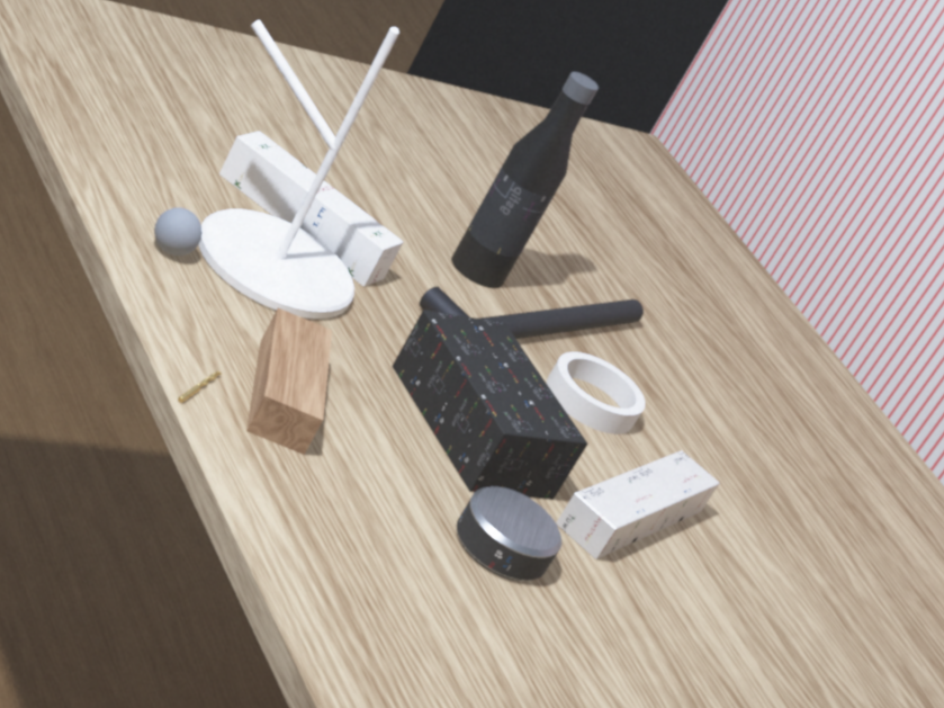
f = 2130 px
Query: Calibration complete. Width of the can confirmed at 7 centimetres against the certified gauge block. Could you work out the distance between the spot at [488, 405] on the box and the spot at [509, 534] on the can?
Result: Approx. 12 centimetres.
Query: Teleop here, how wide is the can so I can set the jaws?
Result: 7 centimetres.
